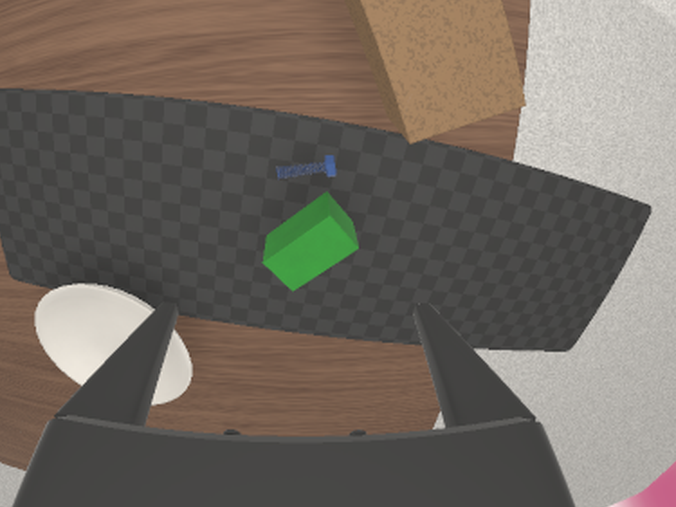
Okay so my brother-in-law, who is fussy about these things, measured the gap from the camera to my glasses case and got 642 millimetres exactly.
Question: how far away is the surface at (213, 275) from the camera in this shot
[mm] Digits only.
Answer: 357

